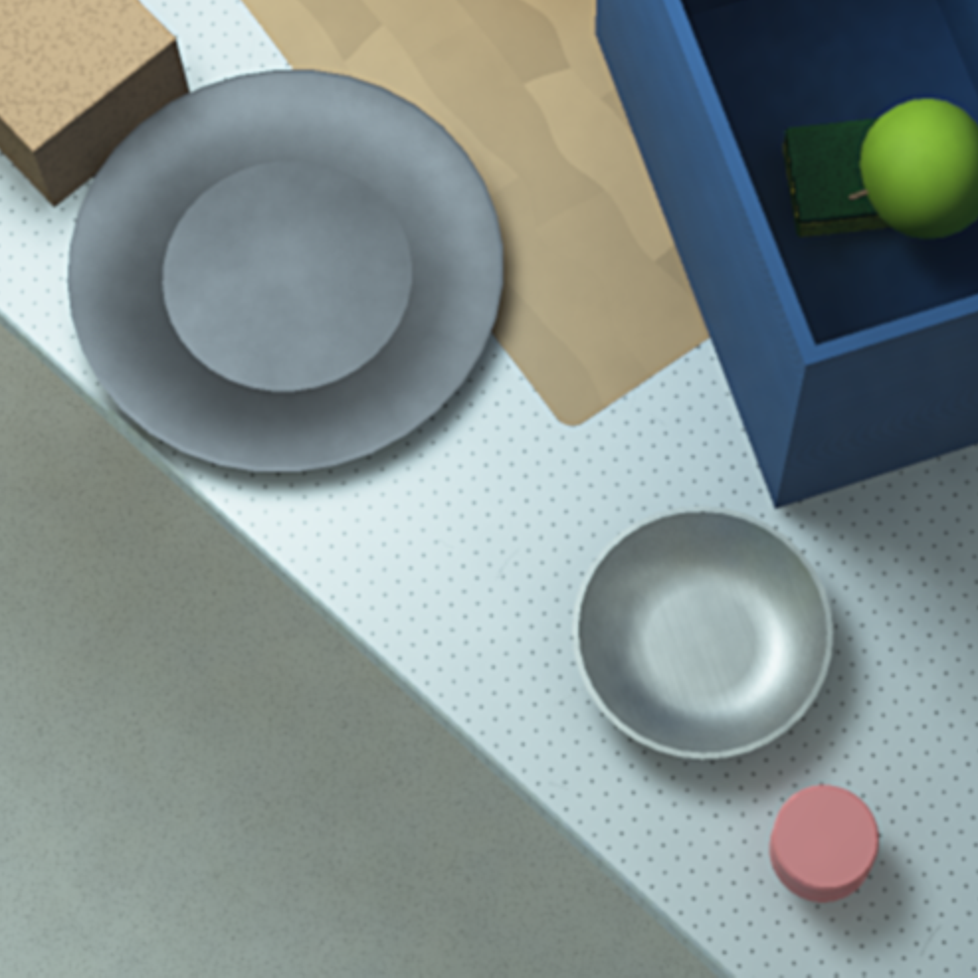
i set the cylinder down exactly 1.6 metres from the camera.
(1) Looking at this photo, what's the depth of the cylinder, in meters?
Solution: 1.6
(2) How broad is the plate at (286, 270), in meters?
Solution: 0.25
